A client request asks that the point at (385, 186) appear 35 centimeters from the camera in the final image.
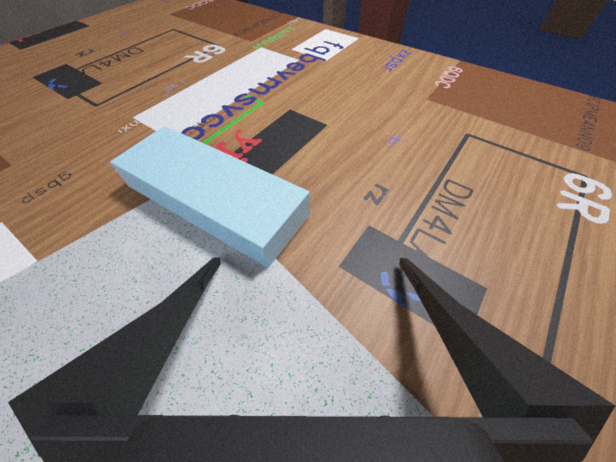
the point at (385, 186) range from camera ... 20 centimeters.
